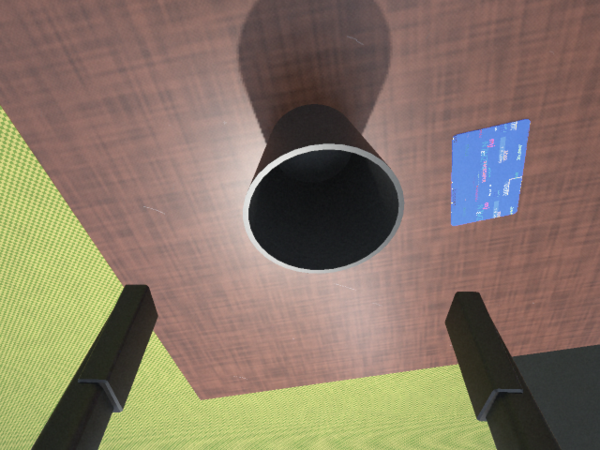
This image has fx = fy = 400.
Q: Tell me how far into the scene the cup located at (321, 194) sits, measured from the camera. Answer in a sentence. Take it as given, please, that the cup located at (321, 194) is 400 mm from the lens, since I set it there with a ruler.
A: You said it's 400 mm.
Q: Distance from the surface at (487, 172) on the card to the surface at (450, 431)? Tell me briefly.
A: Straight line: 3232 mm.
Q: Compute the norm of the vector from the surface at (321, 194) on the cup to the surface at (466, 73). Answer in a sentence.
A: I get 171 mm.
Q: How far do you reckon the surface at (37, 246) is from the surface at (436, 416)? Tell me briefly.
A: 2742 mm
